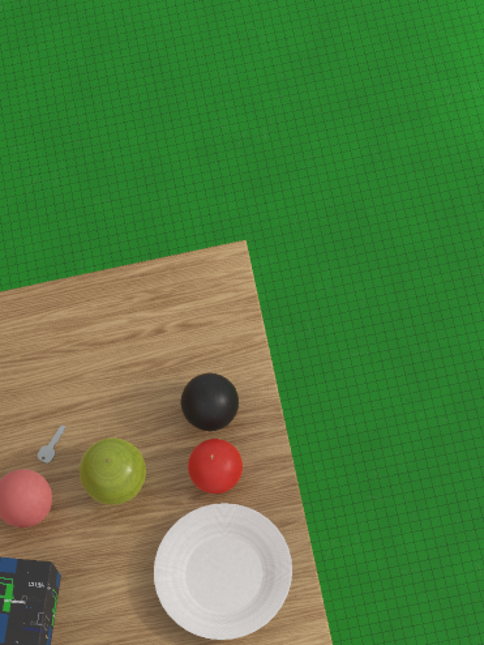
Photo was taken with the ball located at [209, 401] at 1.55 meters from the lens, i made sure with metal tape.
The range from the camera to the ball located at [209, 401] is 1.55 meters.
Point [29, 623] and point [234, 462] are 0.21 meters apart.
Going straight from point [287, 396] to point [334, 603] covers 0.24 meters.
